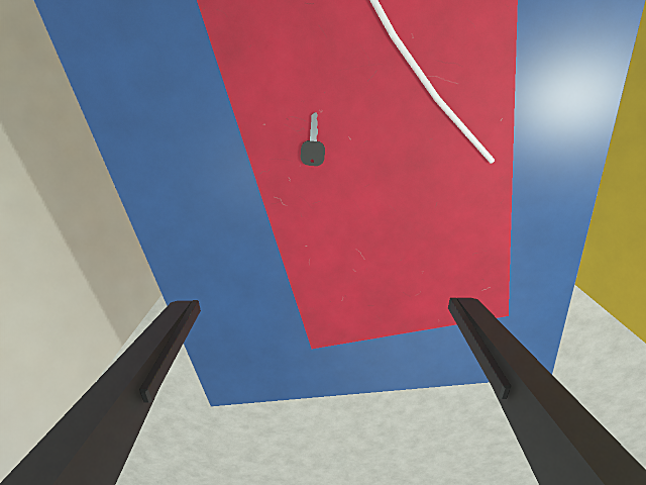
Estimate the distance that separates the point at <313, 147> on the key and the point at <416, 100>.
116 millimetres
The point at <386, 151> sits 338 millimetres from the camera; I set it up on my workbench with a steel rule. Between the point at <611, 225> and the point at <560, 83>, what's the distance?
398 millimetres
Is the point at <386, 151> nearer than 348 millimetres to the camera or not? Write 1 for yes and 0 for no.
1
